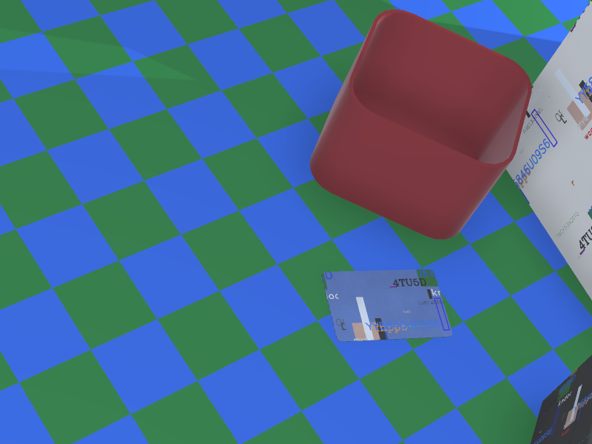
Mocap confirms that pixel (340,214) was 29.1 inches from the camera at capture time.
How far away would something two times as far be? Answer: 58.2 inches
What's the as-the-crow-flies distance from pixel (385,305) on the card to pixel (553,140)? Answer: 6.5 inches
